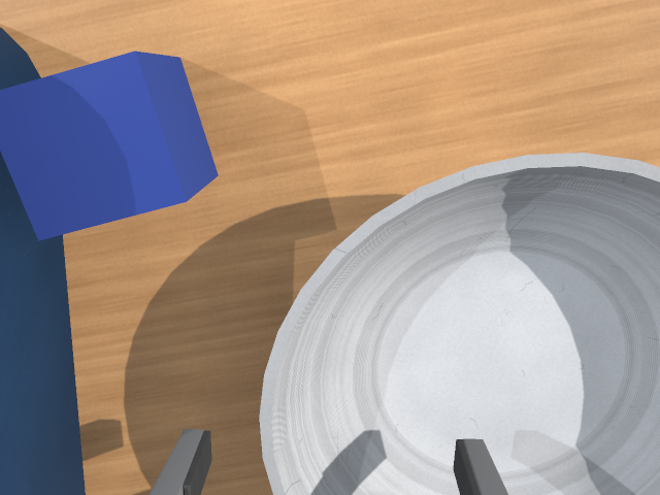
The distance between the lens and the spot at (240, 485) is 20 centimetres.
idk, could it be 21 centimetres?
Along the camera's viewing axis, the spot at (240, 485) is 20 centimetres out.
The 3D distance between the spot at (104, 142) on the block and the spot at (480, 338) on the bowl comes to 12 centimetres.
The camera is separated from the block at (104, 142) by 13 centimetres.
